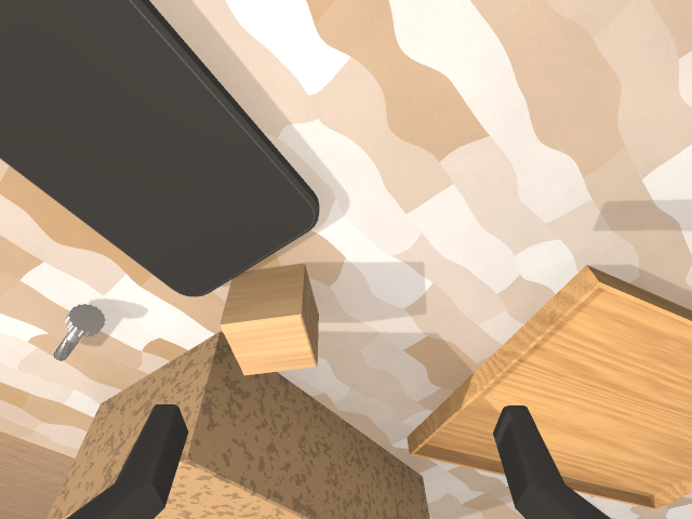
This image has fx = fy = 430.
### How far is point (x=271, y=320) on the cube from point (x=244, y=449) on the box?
6.3 cm

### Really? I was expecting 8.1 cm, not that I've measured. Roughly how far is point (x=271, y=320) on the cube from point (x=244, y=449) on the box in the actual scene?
6.3 cm

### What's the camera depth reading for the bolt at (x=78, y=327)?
18.1 cm

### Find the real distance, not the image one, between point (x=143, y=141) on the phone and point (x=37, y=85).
3.1 cm

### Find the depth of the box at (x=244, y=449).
18 cm

